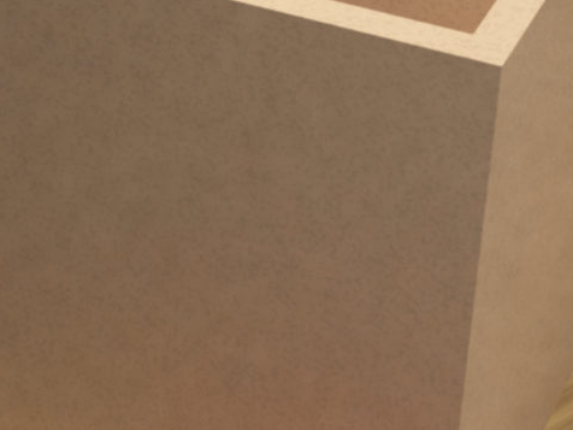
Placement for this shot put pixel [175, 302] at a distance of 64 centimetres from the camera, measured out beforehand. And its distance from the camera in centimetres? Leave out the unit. 64
